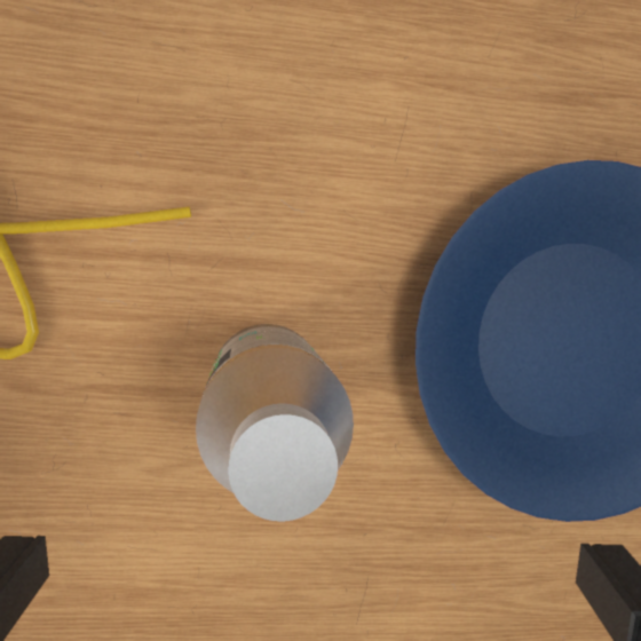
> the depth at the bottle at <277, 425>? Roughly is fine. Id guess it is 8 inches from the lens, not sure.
The distance from the camera to the bottle at <277, 425> is 6 inches.
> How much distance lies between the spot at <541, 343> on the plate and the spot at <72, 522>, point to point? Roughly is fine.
Going straight from the spot at <541, 343> on the plate to the spot at <72, 522> covers 10 inches.
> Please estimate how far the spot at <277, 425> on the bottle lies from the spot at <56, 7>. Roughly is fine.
The distance from the spot at <277, 425> on the bottle to the spot at <56, 7> is 9 inches.
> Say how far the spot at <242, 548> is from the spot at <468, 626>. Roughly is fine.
Going straight from the spot at <242, 548> to the spot at <468, 626> covers 5 inches.
